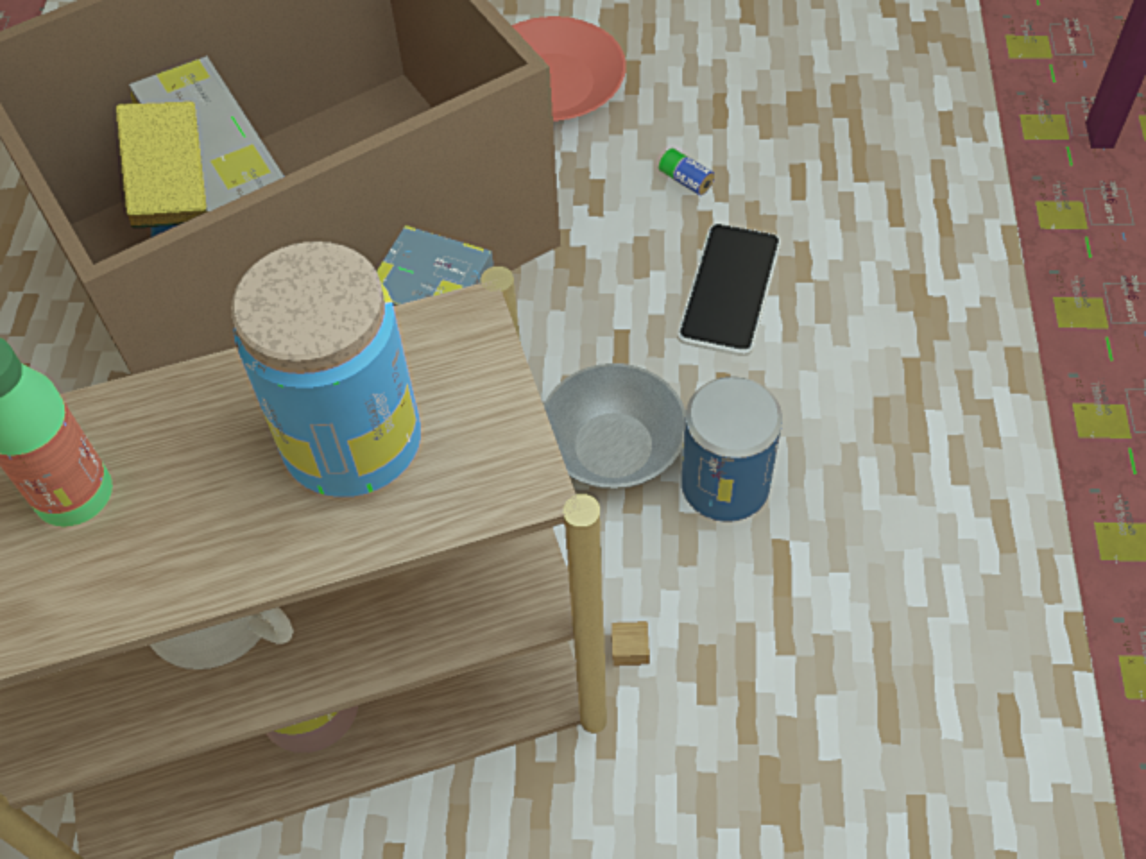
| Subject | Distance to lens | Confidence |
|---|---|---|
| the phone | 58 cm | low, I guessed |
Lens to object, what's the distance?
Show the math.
Actual size ≈ 6.9 cm
Endpoints: (693, 279), (766, 298)
Apparent size = √((766 − 693)² + (298 − 279)²) = 75 px
Focal length ≈ 1330 px
Distance = focal length × actual size ÷ apparent size = 1330 × 6.9 ÷ 75 = 122.4 cm
